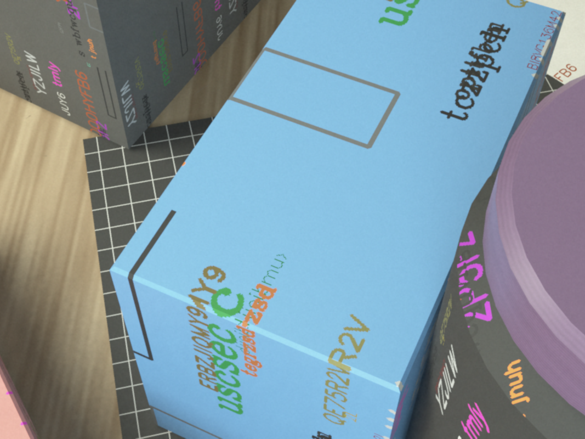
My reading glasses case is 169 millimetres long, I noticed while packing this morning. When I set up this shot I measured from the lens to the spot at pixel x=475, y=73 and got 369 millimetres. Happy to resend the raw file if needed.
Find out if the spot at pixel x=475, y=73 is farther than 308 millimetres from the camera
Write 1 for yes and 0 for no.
1
